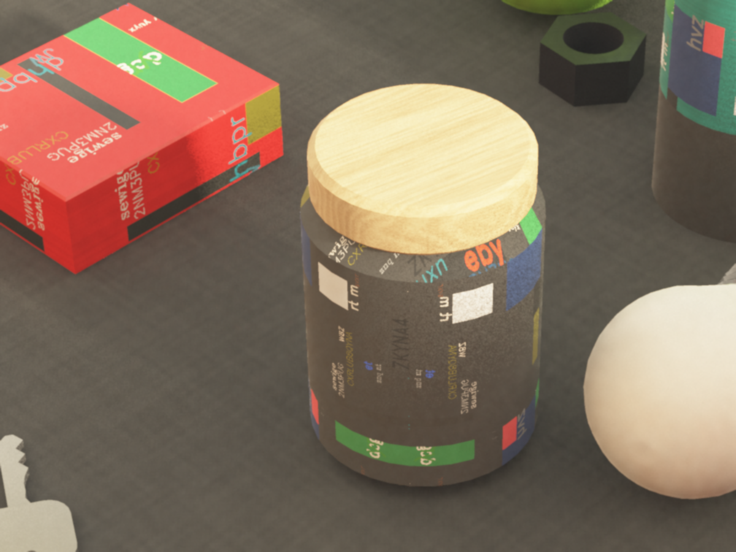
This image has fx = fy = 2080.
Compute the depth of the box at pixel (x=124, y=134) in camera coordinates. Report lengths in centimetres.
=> 64.9 centimeters
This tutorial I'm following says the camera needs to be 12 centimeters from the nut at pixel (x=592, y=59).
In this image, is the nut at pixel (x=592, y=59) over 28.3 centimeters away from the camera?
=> Yes
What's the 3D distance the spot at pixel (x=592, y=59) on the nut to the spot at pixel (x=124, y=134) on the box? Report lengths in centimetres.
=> 16.3 centimeters
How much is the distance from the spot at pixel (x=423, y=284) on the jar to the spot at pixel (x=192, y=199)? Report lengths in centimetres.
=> 16.9 centimeters
